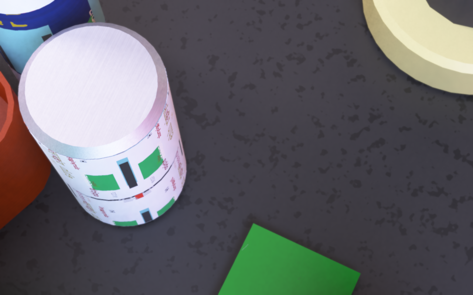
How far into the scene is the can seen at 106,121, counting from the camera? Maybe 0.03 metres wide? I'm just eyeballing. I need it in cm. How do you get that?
Real size ~ 6.6 cm
Endpoints: (52, 163), (168, 82)
Apparent size = sqrt((168 - 52)**2 + (163 - 82)**2) = 141 px
Focal length ~ 840 px
Depth = focal length * real size / apparent size = 840 * 6.6 / 141 = 39.3 cm
